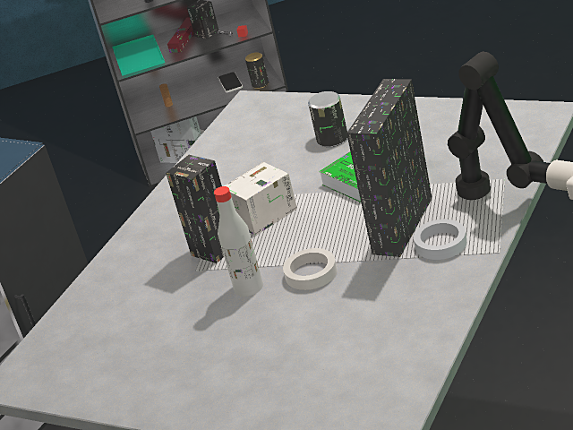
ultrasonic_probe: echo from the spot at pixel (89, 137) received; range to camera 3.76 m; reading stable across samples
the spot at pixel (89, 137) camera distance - 3.76 m
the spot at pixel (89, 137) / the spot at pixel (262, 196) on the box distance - 1.96 m
